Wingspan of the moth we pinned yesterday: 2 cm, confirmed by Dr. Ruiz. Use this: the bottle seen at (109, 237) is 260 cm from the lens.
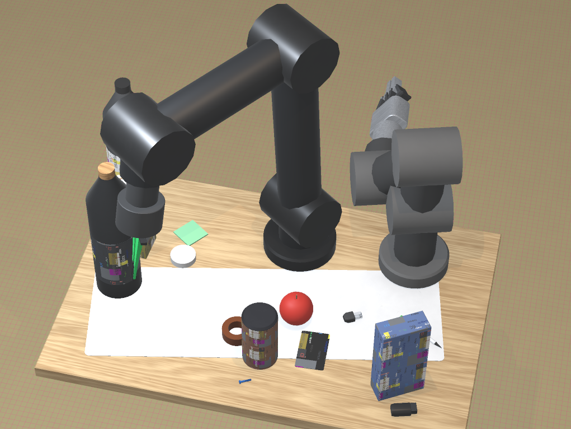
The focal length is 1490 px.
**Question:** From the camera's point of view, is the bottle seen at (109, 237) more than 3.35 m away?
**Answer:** no

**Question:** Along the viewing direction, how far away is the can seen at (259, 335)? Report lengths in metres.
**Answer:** 2.54

